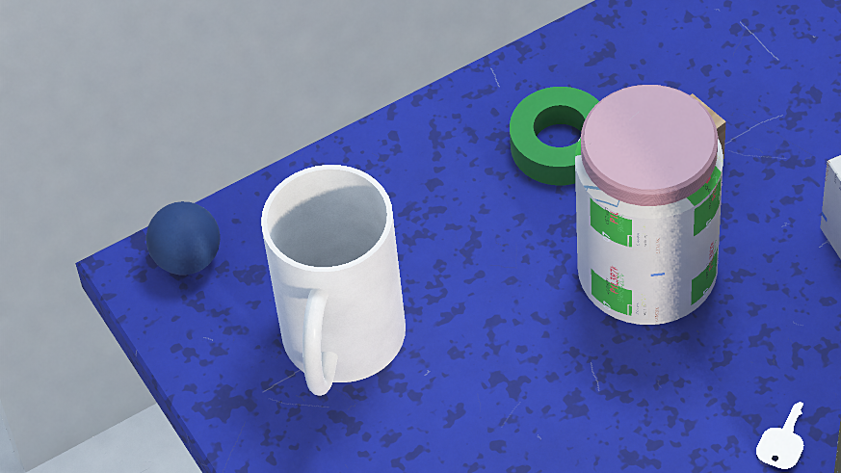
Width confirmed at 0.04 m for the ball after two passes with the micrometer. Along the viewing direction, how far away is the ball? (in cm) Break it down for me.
Physical size = 4.0 cm (your figure)
Edge pixels: (157, 264), (209, 212)
Size in the image = sqrt((209 - 157)**2 + (264 - 212)**2) = 74 px
Focal length ~ 2750 px
Depth = focal length * physical size / size in the image = 2750 * 4.0 / 74 = 148.6 cm
